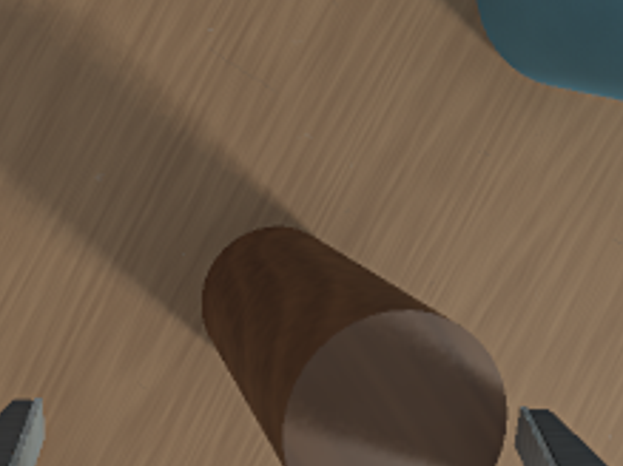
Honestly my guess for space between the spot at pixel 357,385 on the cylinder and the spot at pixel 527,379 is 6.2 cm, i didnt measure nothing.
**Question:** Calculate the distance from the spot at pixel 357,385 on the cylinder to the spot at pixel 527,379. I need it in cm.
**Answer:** 11.5

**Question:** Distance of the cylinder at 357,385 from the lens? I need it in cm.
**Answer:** 13.4

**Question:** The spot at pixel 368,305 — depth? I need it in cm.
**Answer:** 13.8

